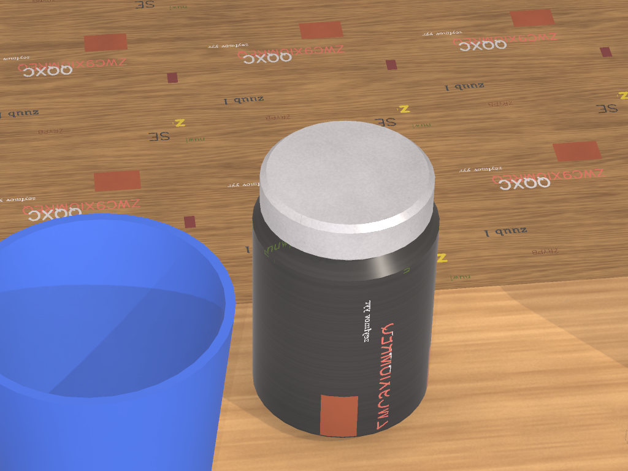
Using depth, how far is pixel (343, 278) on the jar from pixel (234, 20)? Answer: Looks like 62.2 inches.
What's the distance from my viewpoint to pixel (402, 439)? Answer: About 29.5 inches from the camera.
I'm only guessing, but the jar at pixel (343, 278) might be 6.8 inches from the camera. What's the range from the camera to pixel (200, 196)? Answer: Approximately 80.3 inches.
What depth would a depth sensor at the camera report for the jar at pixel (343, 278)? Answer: 27.3 inches from the camera.
